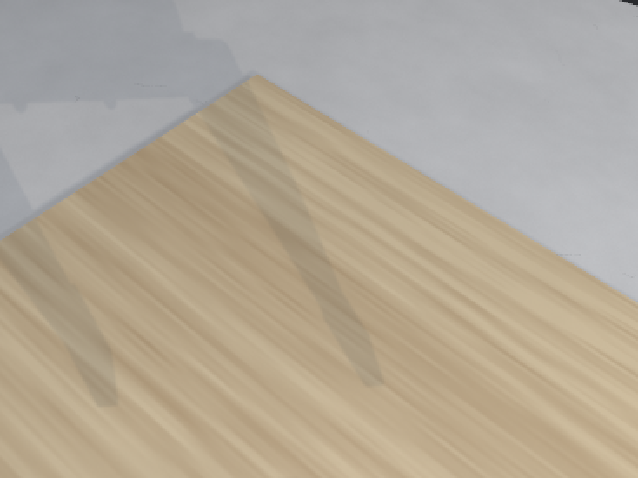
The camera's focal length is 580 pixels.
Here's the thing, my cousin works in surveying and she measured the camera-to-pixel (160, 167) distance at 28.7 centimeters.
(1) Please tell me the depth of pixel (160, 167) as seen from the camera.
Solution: 28.7 centimeters
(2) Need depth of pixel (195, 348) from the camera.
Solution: around 22.4 centimeters
